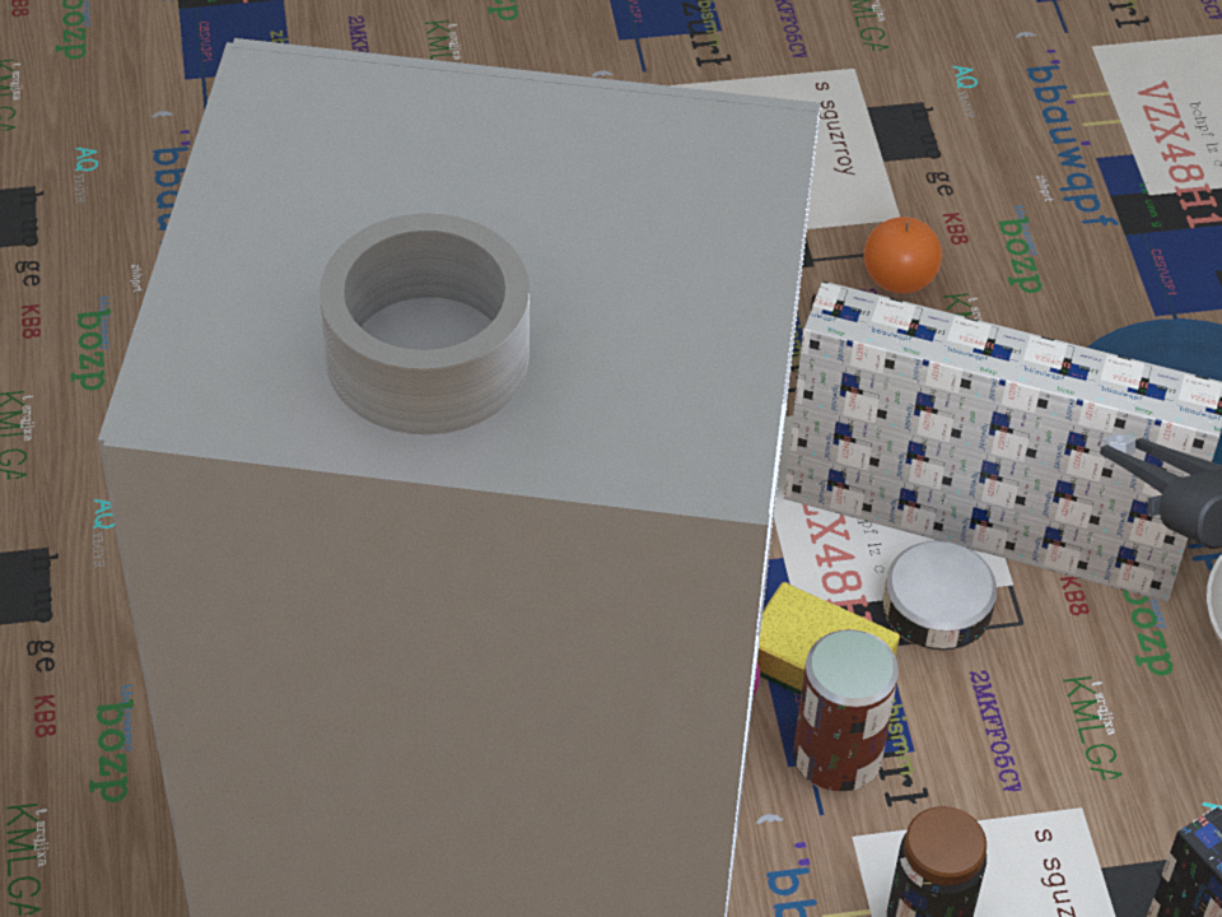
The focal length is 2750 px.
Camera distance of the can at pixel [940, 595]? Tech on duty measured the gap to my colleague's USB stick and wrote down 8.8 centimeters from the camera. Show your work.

True size: about 8.4 cm
Endpoints: (885, 584), (993, 606)
Size in pixels = sqrt((993 - 885)^2 + (606 - 584)^2) = 110 px
Distance from the camera = focal length * true size / size in pixels = 2750 * 8.4 / 110 = 210.0 cm
